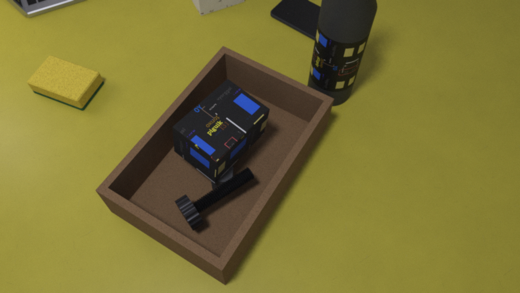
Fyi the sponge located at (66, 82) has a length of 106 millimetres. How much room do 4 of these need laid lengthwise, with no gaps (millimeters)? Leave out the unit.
424
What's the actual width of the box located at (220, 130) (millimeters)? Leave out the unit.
130
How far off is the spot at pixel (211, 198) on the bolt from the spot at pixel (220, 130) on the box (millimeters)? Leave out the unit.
96
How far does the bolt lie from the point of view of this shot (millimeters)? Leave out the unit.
605
